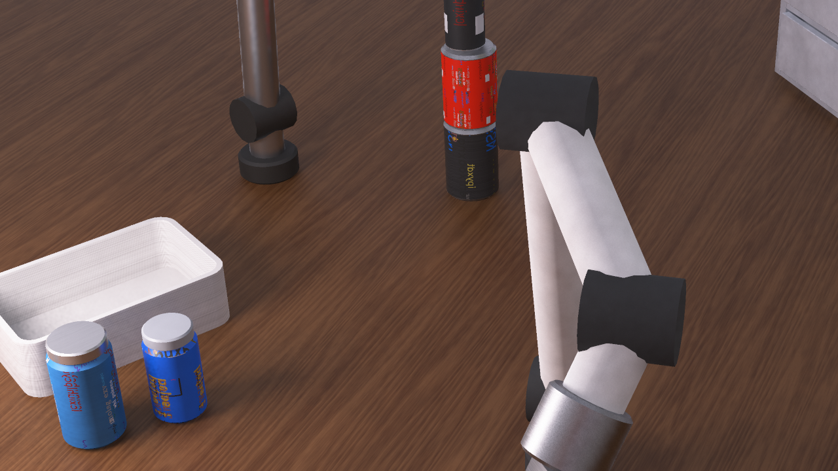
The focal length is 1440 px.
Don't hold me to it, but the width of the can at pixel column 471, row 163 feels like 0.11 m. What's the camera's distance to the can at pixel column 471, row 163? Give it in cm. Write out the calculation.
Physical size: about 7.2 cm
Endpoints: (445, 161), (497, 160)
Size in pixels = sqrt((497 - 445)^2 + (161 - 160)^2) = 52 px
Distance = focal length * physical size / size in pixels = 1440 * 7.2 / 52 = 199.4 cm
